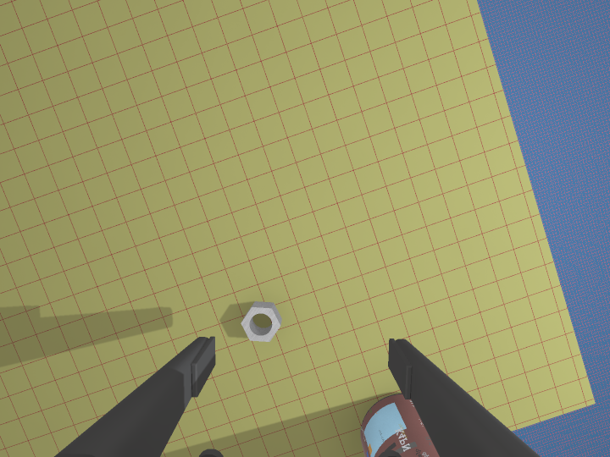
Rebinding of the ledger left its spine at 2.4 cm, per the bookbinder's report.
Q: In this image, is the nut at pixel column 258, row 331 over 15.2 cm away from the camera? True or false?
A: true
